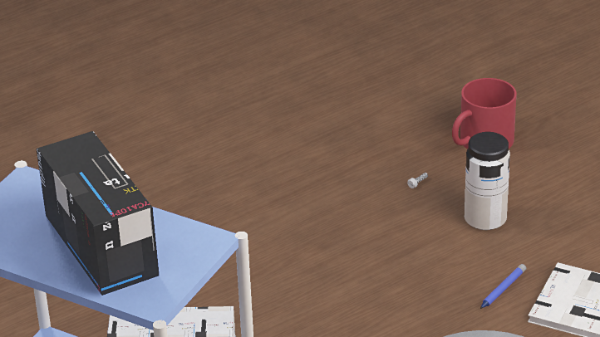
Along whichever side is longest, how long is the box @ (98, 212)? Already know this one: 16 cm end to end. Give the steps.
Real size = 16.0 cm (your figure)
Answer: 16.0 cm
